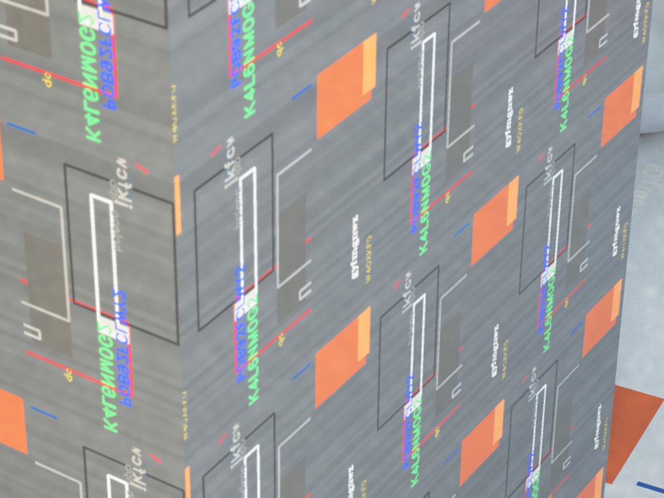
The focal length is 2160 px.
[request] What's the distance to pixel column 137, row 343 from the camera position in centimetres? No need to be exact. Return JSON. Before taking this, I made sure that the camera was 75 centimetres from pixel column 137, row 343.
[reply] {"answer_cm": 75}
